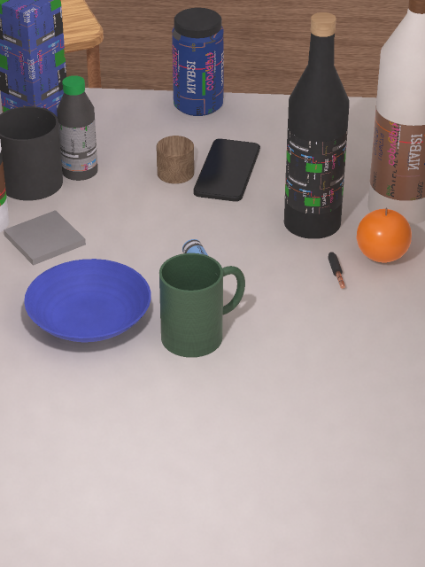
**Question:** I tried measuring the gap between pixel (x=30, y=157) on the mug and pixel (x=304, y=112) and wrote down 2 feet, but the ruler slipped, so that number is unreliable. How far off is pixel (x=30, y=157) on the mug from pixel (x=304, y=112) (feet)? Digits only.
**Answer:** 1.3

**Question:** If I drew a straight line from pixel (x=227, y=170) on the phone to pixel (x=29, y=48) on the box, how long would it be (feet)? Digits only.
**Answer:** 1.1

